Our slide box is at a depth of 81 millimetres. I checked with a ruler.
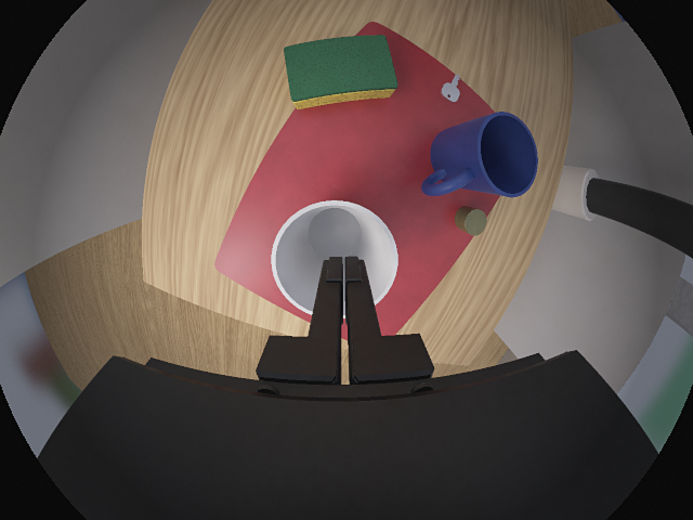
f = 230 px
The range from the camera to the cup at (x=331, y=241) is 238 millimetres.
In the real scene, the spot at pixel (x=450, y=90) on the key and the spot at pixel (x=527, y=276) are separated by 505 millimetres, point to point.
